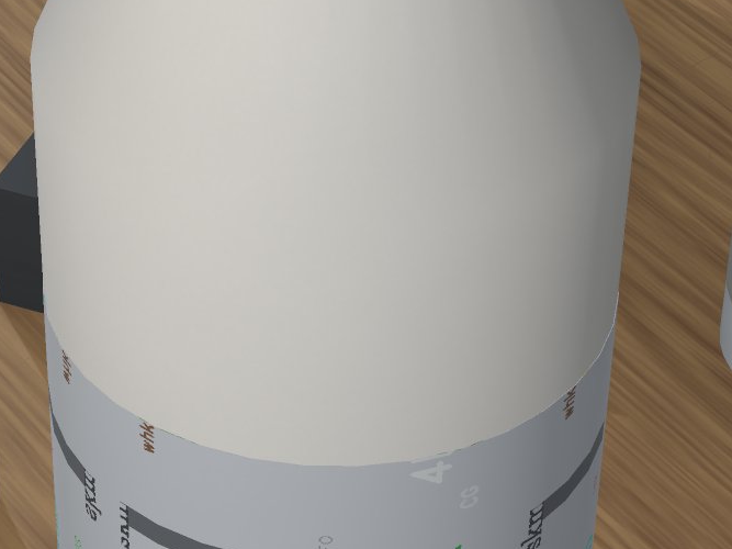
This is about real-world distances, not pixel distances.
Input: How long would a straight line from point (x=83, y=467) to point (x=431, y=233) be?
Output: about 6.9 cm
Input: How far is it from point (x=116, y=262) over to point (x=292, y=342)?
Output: about 2.4 cm
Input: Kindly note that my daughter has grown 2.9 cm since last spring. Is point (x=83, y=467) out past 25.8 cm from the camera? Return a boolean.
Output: true
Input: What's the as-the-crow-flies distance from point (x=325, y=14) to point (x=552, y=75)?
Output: about 3 cm
